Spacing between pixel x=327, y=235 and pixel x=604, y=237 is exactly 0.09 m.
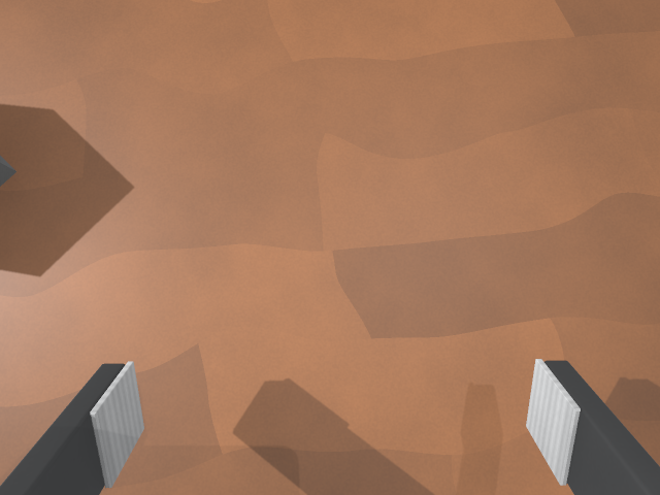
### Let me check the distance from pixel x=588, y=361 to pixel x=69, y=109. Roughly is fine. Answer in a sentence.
As the crow flies, pixel x=588, y=361 to pixel x=69, y=109 is 0.19 m.

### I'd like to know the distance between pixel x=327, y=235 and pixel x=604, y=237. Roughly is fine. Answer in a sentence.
The vector from pixel x=327, y=235 to pixel x=604, y=237 has a length of 0.09 m.

